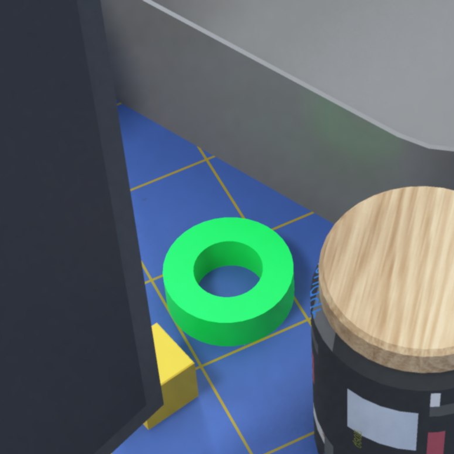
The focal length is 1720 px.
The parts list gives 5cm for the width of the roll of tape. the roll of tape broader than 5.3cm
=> No.
